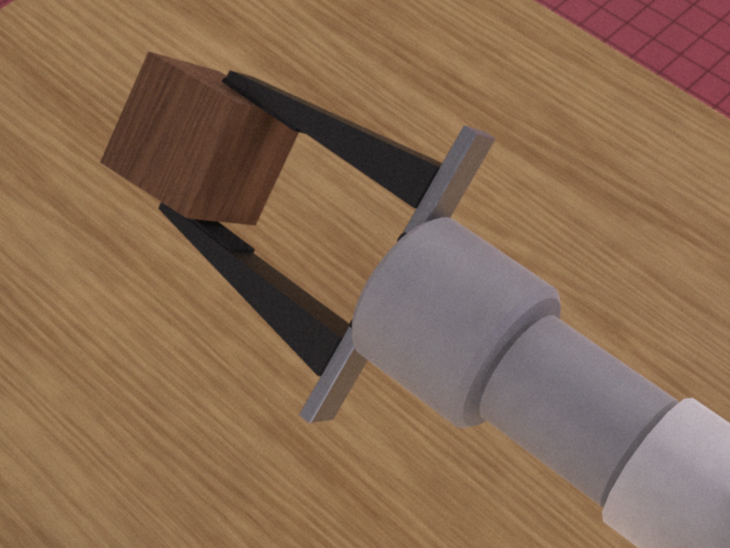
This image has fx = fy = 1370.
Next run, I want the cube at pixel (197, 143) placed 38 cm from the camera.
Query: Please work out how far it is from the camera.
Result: The depth is 50.3 cm.
